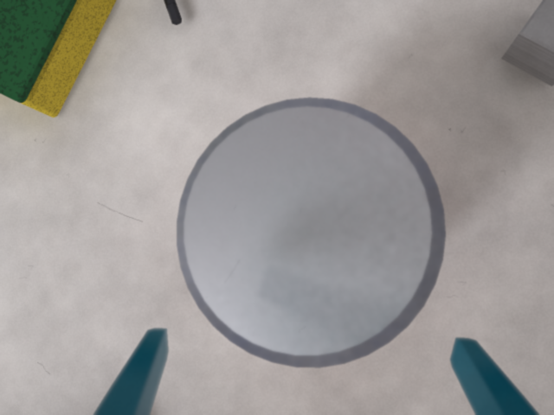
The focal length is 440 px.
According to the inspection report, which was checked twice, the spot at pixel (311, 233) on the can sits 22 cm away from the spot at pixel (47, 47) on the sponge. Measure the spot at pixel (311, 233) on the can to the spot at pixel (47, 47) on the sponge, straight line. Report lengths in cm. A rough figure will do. 22
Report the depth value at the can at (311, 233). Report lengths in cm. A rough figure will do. 13
